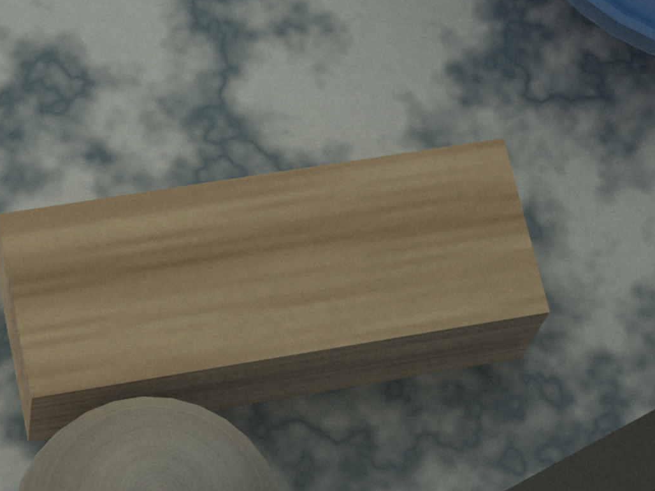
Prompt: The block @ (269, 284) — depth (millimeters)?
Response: 630 mm from the camera.

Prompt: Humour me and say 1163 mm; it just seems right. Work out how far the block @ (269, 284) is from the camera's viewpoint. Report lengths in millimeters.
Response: It's 630 mm away.

